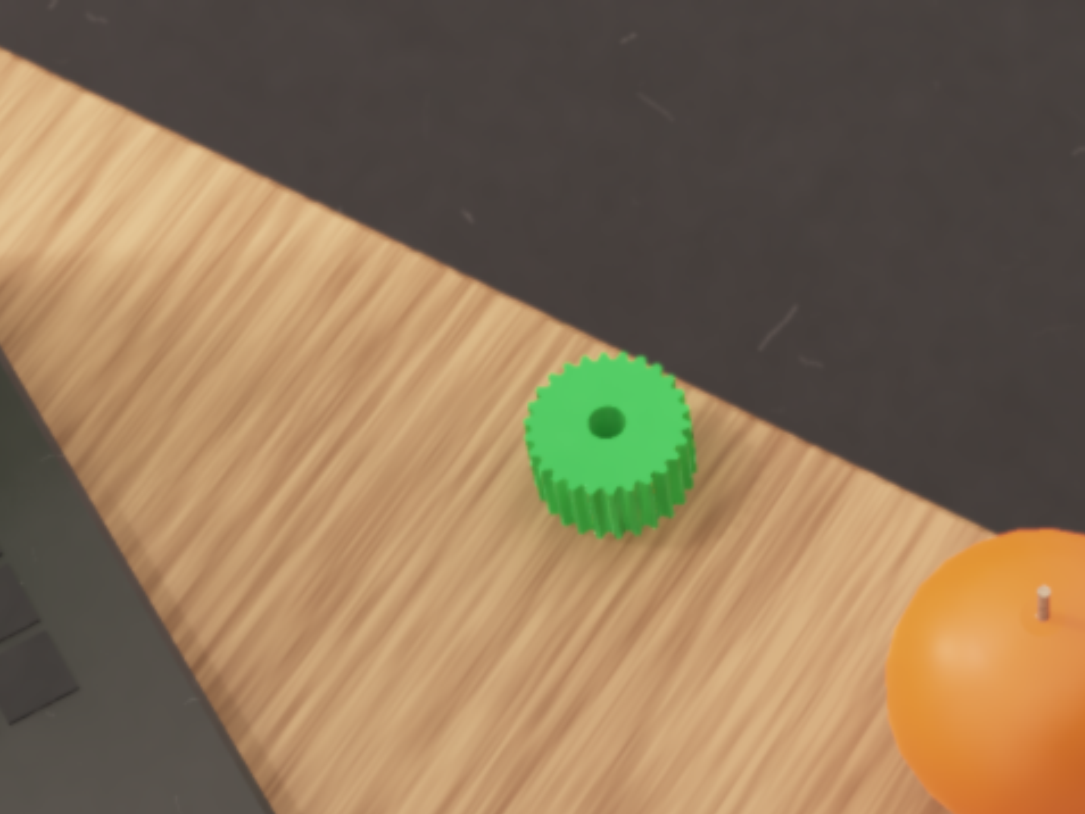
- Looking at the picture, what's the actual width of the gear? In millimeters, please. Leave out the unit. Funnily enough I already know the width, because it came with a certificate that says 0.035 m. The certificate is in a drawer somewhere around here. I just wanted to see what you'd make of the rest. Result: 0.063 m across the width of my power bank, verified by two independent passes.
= 35
